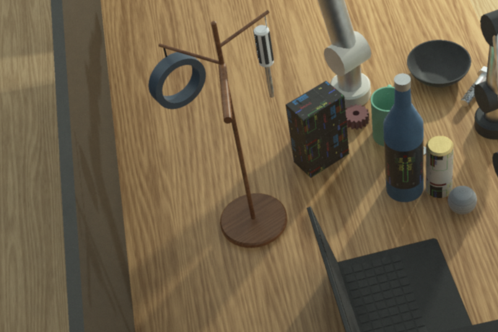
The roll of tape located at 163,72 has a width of 0.1 m.
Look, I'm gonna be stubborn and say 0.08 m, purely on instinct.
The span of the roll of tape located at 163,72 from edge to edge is 0.1 m.
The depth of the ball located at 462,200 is 2.01 m.
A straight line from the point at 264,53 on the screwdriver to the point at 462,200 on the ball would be 0.5 m long.
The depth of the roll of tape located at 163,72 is 1.76 m.
